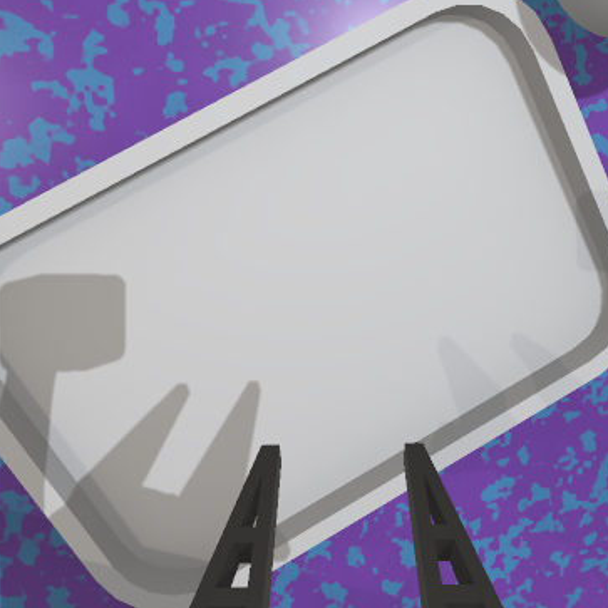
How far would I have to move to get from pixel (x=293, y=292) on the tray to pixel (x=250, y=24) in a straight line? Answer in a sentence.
The distance is about 10 cm.

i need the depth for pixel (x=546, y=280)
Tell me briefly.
Approximately 21.1 cm.

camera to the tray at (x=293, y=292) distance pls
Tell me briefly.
Roughly 20.2 cm.

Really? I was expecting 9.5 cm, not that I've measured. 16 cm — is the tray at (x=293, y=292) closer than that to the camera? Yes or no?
No

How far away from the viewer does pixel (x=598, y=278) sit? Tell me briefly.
About 21.3 cm from the camera.

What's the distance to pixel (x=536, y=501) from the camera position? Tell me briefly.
About 24.2 cm.

